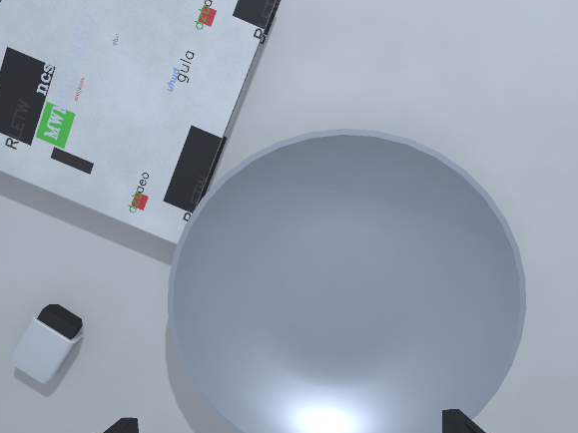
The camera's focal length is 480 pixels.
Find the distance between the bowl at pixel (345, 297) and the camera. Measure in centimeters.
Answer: about 29 cm
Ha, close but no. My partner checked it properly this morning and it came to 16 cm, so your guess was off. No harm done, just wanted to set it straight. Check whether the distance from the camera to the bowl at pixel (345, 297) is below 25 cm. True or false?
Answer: true
